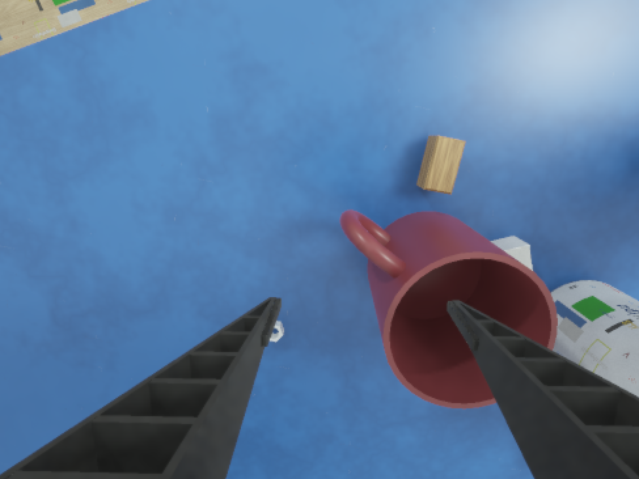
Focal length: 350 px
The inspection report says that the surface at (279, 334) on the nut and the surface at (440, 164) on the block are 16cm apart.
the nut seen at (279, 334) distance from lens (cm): 25.8
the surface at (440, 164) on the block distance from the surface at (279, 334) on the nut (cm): 16
